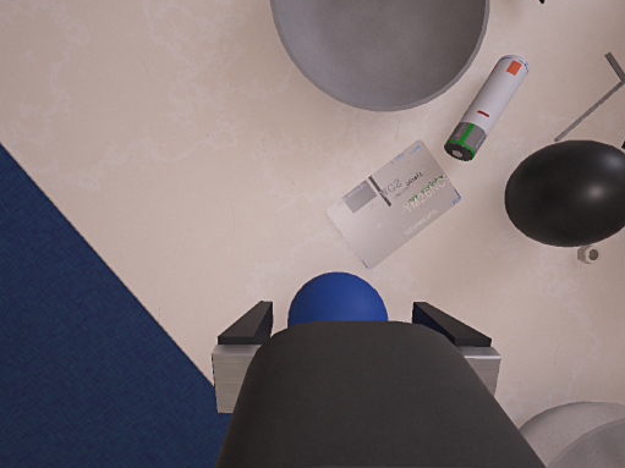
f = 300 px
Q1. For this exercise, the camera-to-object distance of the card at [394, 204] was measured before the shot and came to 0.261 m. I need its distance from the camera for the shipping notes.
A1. 0.261 m.

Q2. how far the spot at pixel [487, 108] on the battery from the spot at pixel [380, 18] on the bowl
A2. 0.112 m.

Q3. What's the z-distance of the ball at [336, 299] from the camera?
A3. 0.195 m.

